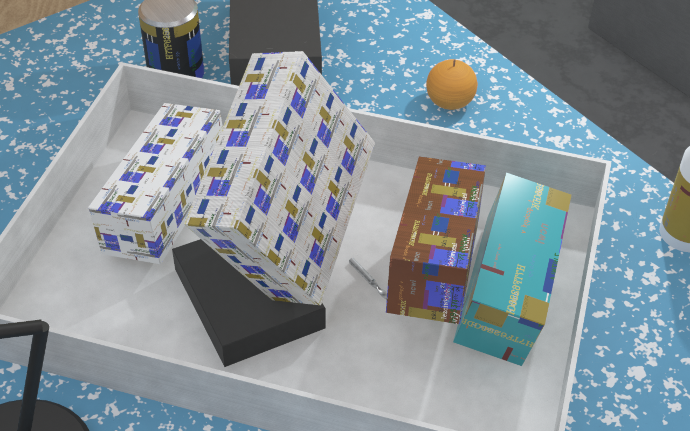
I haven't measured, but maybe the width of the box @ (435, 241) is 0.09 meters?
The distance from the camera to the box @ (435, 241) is 1.04 meters.
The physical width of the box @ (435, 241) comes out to 0.07 meters.
